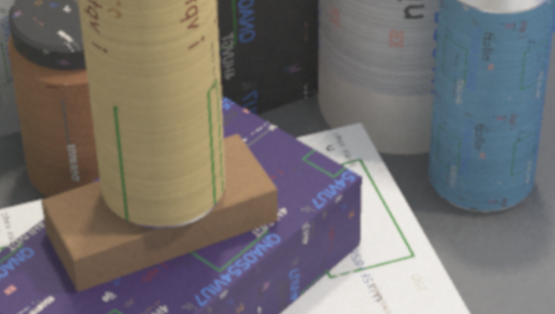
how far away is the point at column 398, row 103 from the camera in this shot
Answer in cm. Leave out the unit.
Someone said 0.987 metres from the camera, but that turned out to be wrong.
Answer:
84.3
